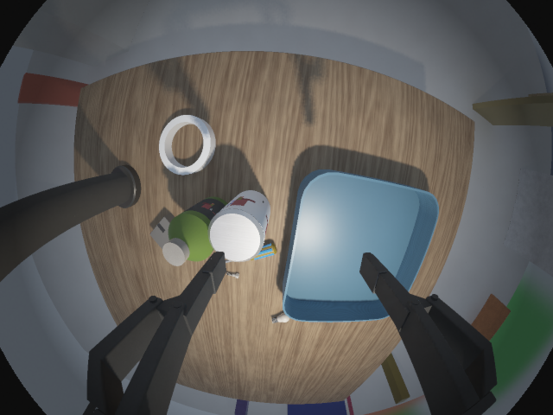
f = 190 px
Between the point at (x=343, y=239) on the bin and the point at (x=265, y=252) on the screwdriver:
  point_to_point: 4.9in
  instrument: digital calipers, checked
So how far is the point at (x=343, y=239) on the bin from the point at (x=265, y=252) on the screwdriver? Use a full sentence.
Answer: In the real scene, the point at (x=343, y=239) on the bin and the point at (x=265, y=252) on the screwdriver are separated by 4.9in, point to point.
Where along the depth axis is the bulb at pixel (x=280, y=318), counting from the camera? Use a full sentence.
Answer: Seen from the camera, the bulb at pixel (x=280, y=318) lies at a depth of 12.9in.
